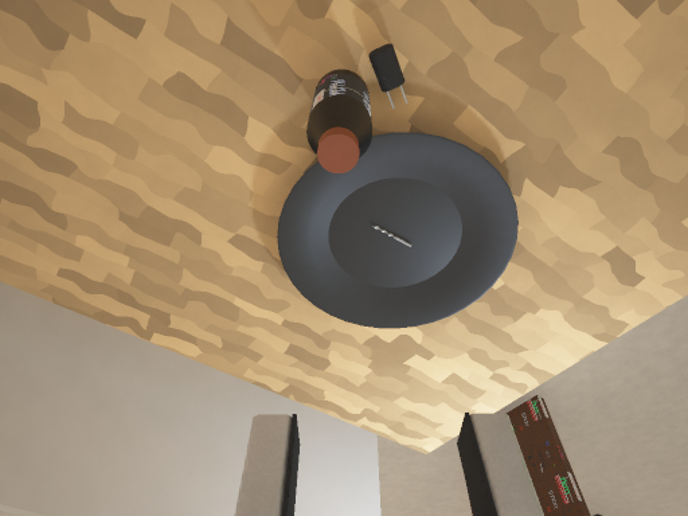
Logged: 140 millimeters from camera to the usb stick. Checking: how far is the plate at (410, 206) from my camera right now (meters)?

0.472 m

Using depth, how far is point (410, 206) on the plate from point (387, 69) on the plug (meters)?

0.15 m

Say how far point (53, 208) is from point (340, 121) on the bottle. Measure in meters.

0.374 m

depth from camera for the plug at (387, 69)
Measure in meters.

0.373 m

